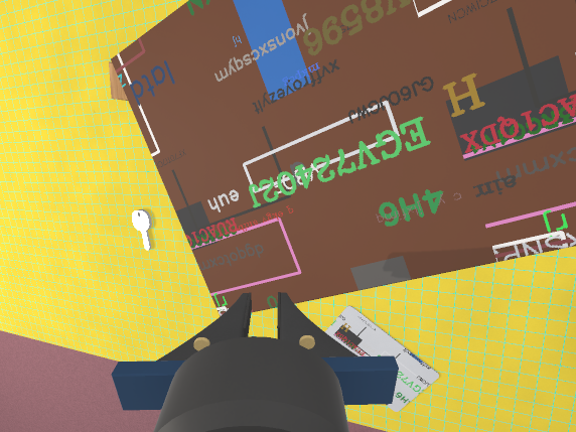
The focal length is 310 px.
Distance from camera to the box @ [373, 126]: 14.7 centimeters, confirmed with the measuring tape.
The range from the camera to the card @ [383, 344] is 25.1 centimeters.
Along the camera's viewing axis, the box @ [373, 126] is 14.7 centimeters out.
